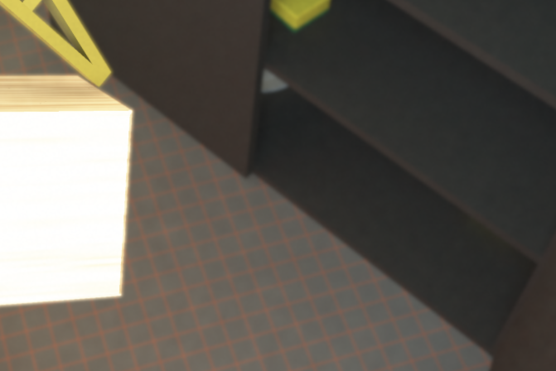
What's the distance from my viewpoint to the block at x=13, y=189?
~19 cm
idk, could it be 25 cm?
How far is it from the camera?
~19 cm
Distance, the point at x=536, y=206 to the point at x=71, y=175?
~105.7 cm
